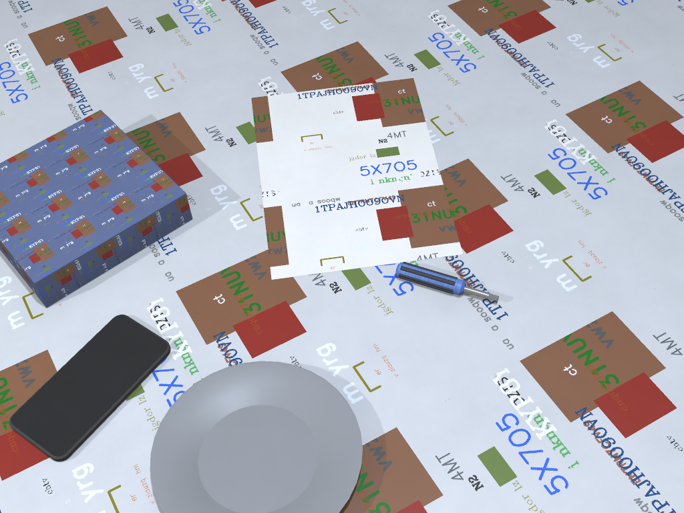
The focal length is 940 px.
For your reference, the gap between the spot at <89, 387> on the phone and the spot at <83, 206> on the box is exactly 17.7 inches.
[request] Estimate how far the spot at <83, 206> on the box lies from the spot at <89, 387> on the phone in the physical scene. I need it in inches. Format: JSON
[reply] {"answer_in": 17.7}
